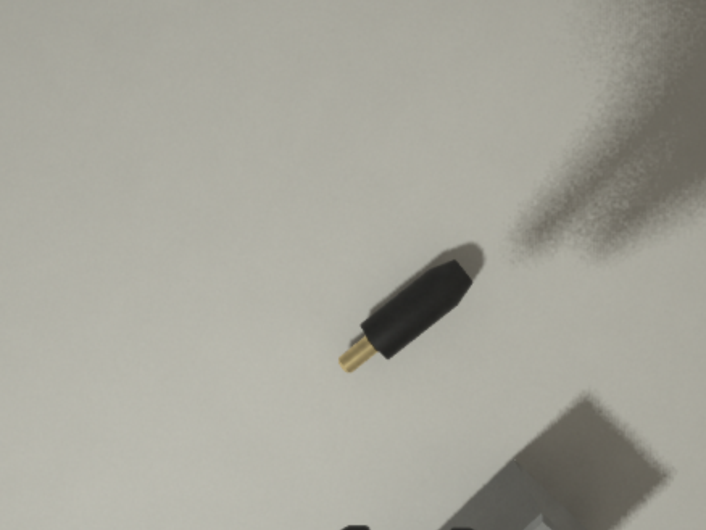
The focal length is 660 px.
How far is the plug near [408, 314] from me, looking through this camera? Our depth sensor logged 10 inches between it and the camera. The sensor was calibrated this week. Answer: I'll go with the given 10 inches.
